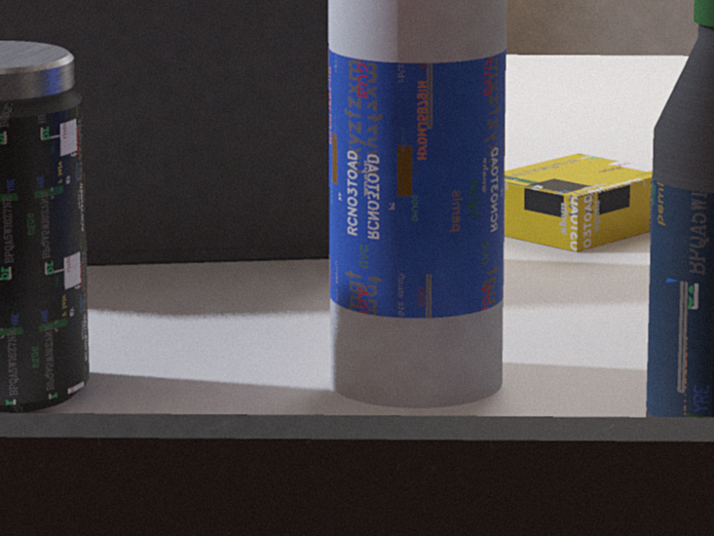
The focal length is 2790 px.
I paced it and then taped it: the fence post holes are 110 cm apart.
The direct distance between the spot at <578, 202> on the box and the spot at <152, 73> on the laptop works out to 23.3 cm.
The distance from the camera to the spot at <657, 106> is 182.7 cm.
